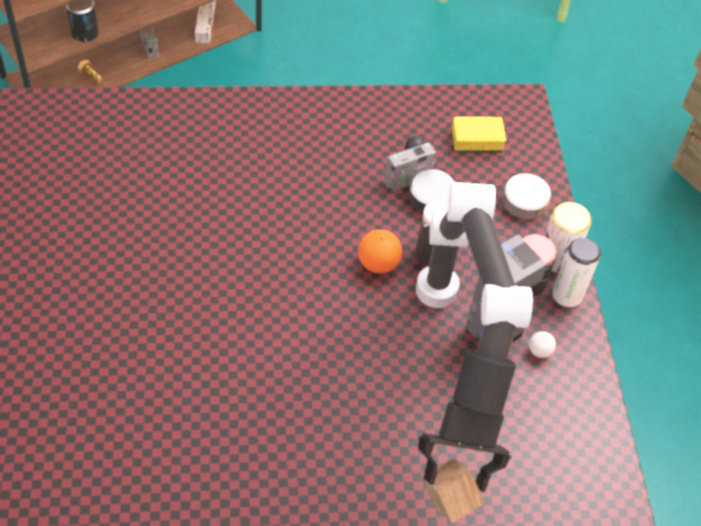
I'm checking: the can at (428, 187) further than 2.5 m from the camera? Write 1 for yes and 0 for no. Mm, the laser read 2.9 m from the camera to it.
1
